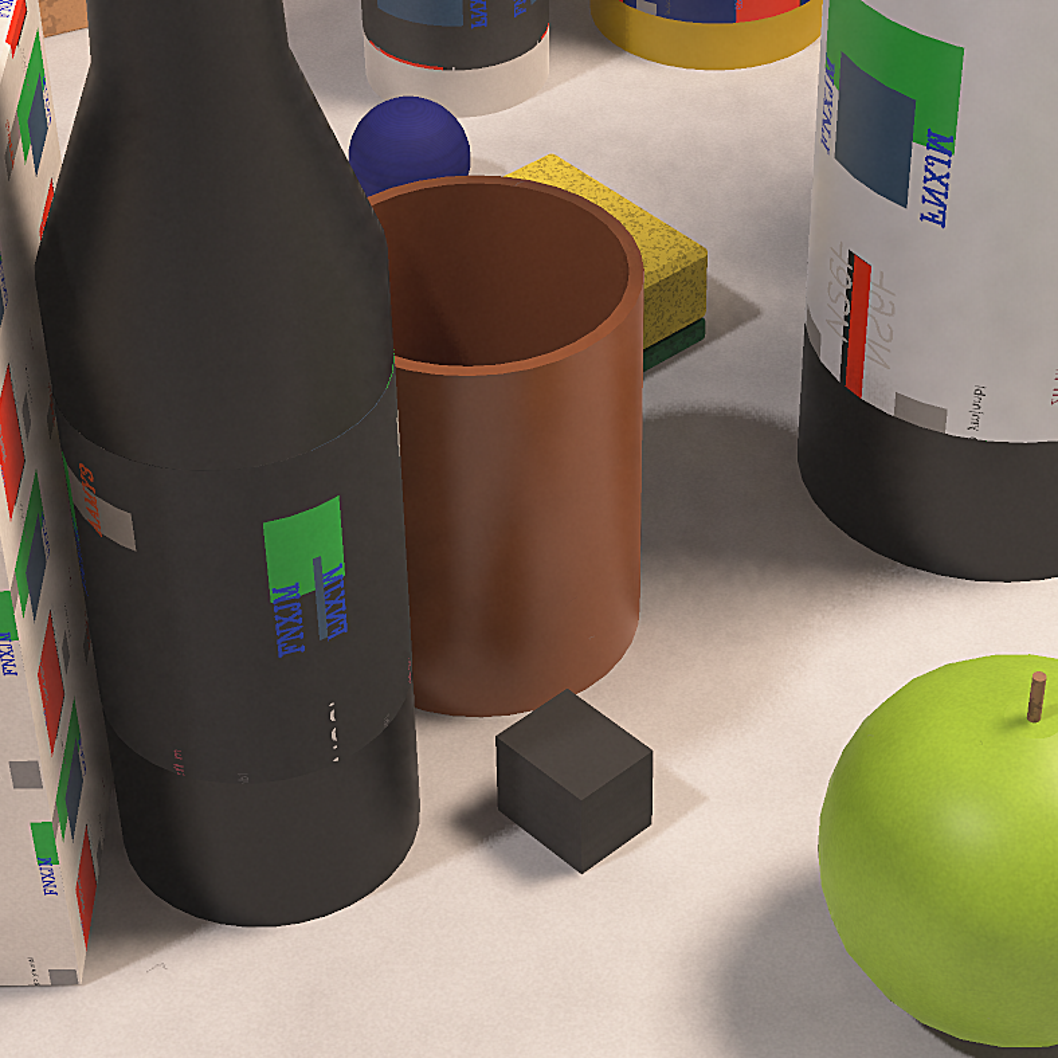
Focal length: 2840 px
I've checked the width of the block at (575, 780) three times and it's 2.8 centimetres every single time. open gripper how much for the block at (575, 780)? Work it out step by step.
Actual size = 2.8 cm (as stated)
There's nothing to calculate: the width is 2.8 cm.
